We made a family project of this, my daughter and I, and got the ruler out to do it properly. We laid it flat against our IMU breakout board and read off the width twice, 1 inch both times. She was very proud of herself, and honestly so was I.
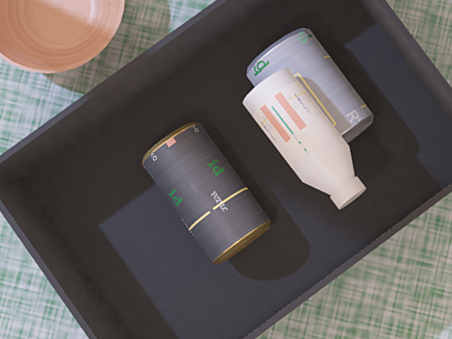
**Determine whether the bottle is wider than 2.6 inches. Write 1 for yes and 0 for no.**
0

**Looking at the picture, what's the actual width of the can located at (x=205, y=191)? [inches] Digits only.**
2.5

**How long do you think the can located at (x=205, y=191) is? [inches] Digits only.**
4.9

